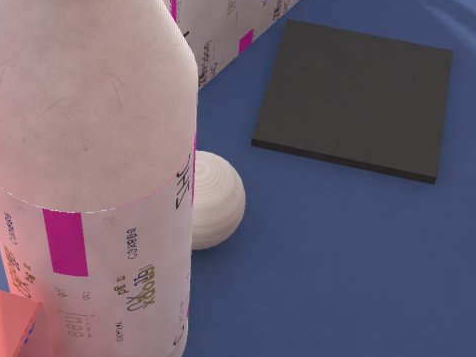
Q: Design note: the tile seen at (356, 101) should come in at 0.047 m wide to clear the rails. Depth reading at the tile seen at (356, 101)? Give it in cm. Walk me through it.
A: Physical span ≈ 7.2 cm
Endpoints: (269, 81), (444, 117)
Apparent span = √((444 - 269)² + (117 - 81)²) = 179 px
Focal length ≈ 920 px
Depth = focal length × physical span / apparent span = 920 × 7.2 / 179 = 37.0 cm
